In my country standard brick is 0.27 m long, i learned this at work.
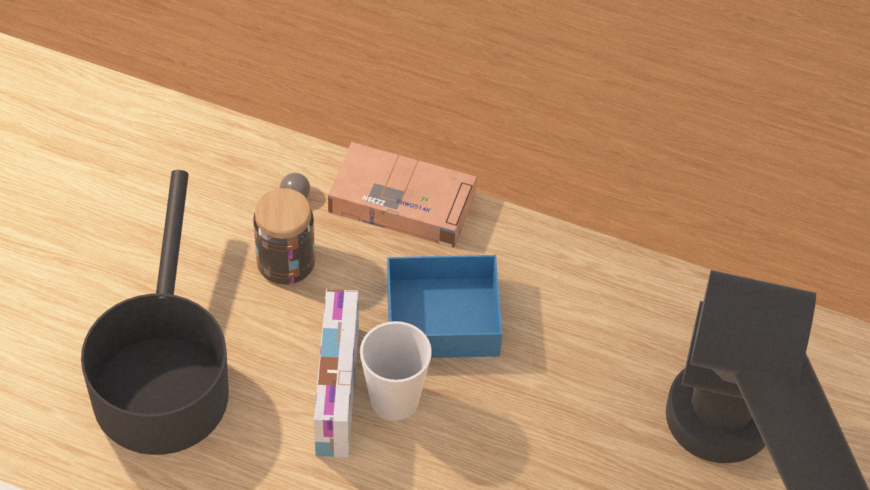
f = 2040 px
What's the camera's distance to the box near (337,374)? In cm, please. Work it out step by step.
Actual size ≈ 4.3 cm
Endpoints: (318, 371), (355, 374)
Apparent size = √((355 - 318)² + (374 - 371)²) = 37 px
Distance = focal length · actual size / apparent size = 2040 · 4.3 / 37 = 237.1 cm
